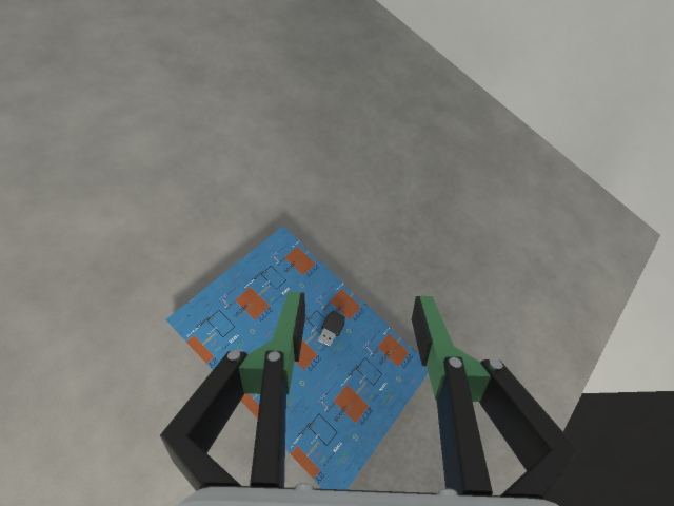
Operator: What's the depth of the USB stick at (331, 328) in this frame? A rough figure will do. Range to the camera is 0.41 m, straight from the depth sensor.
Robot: 0.41 m
